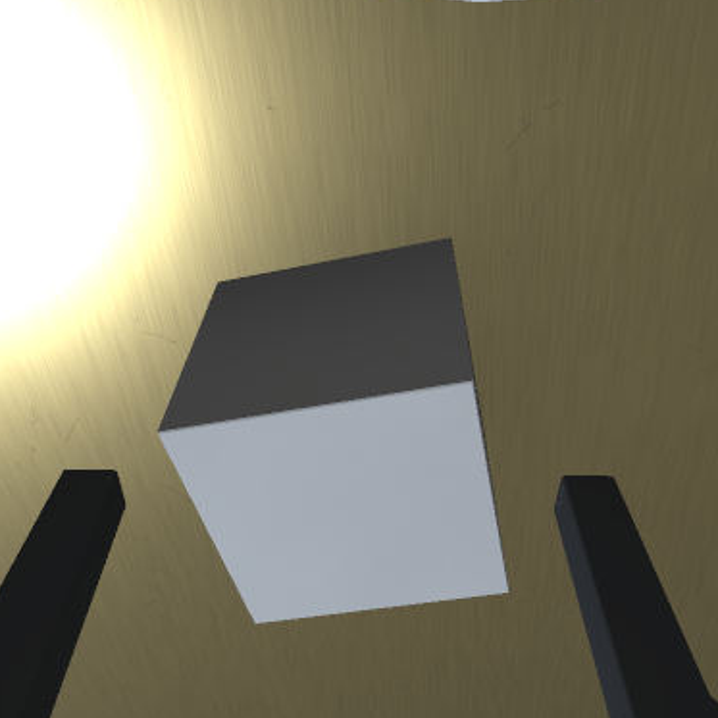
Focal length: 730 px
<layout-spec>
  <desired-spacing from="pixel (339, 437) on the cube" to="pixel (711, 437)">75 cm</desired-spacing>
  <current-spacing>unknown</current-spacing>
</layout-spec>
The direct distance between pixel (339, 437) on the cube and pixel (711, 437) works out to 12.7 cm.
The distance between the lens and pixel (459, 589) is 15.8 cm.
